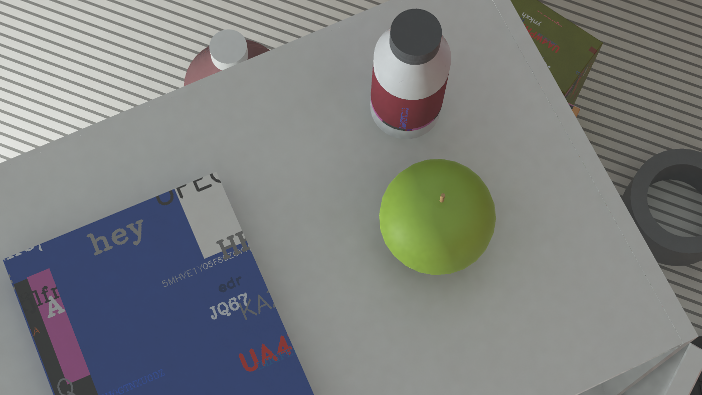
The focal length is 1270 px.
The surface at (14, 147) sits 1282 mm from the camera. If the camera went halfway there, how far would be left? Going by the figure you gave, it's 641 mm.
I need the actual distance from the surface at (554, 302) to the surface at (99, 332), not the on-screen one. 277 mm
